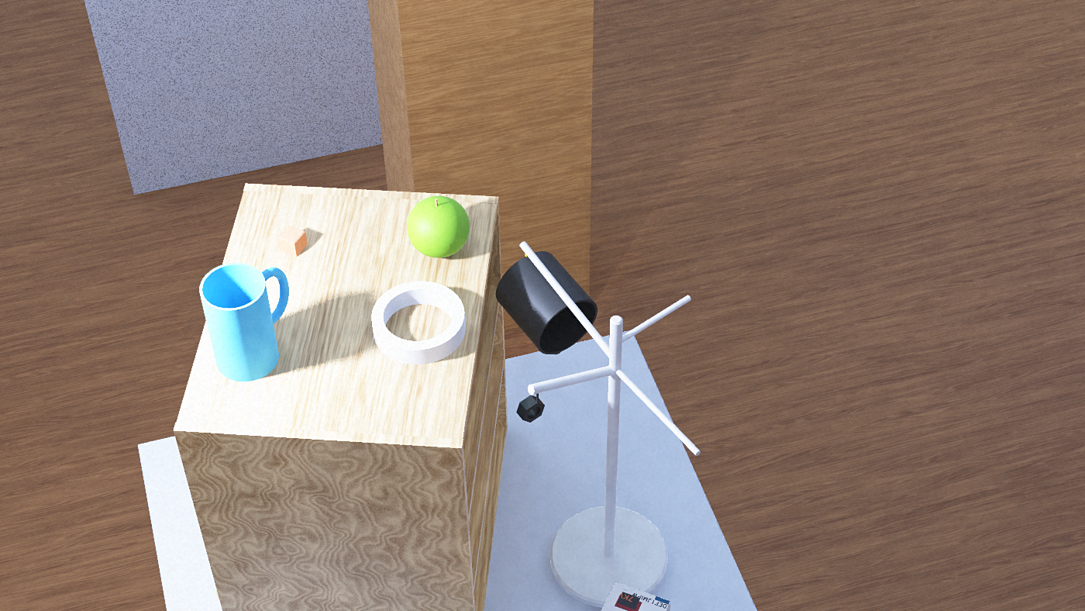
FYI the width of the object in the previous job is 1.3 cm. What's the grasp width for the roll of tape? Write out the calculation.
Distance ≈ 185.8 cm
Opposite edges: (372, 322), (464, 322)
Apparent size = 464 - 372 = 92 px
Focal length ≈ 1720 px
True size = distance × apparent size / focal length = 185.8 × 92 / 1720 = 9.9 cm
